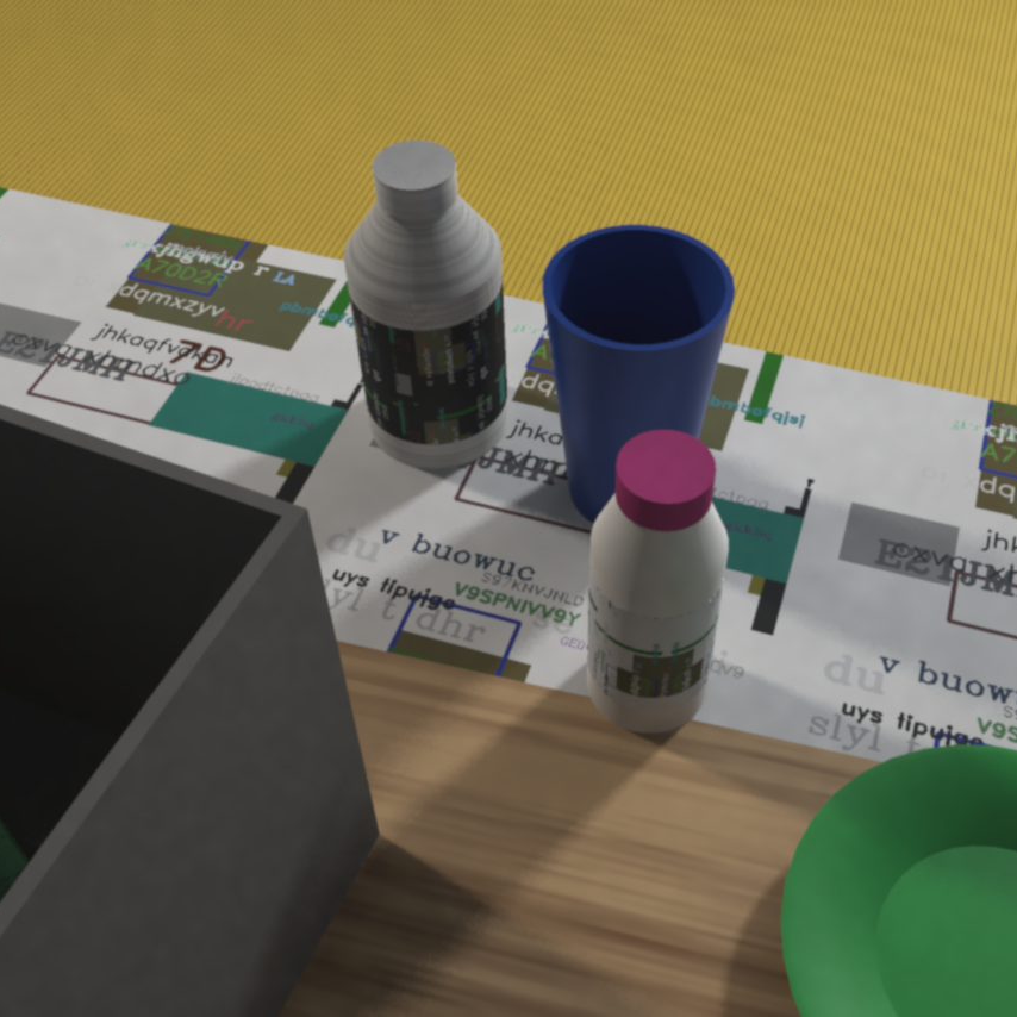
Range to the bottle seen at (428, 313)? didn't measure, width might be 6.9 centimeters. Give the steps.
Actual size ~ 5.8 cm
Endpoints: (352, 309), (503, 300)
Apparent size = sqrt((503 - 352)**2 + (309 - 300)**2) = 151 px
Focal length ~ 1340 px
Distance = focal length * actual size / apparent size = 1340 * 5.8 / 151 = 51.5 cm
